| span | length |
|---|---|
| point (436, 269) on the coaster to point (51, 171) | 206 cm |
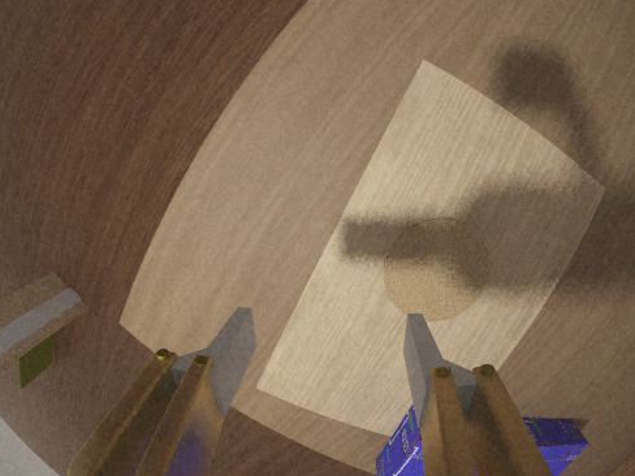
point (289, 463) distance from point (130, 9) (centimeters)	275
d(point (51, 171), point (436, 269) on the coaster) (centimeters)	206
